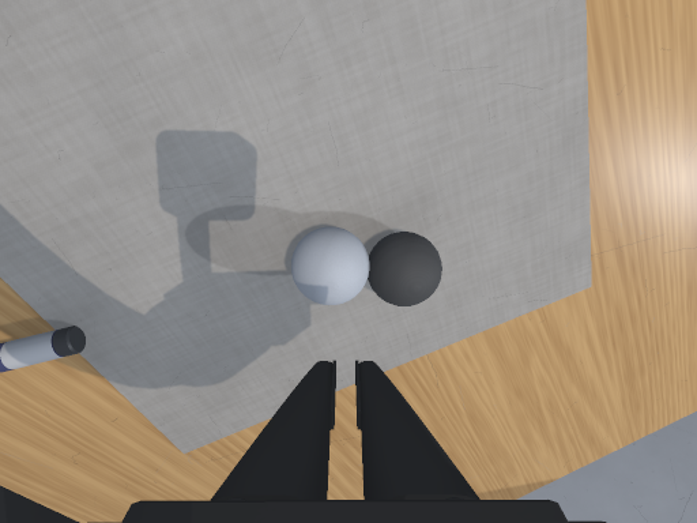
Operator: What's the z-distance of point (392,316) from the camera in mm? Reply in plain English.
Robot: 260 millimetres, roughly.
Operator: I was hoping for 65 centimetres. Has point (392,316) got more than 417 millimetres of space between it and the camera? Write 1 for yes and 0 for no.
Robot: 0
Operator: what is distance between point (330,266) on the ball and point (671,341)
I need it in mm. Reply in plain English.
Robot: About 335 millimetres apart.
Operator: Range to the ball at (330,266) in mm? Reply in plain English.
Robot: Roughly 186 millimetres from the viewpoint.
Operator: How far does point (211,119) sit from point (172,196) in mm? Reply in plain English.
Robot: That's roughly 45 millimetres.
